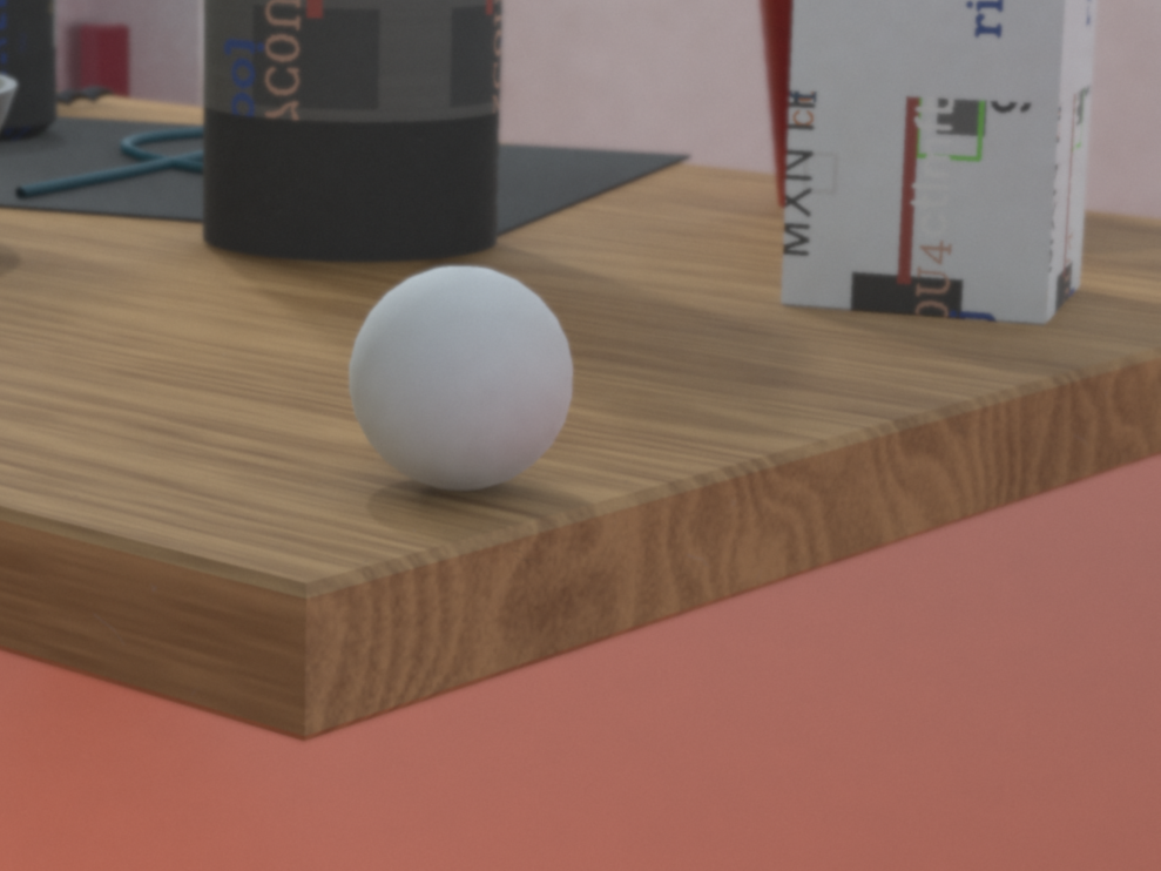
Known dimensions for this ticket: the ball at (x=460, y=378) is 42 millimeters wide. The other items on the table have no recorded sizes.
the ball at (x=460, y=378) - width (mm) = 42
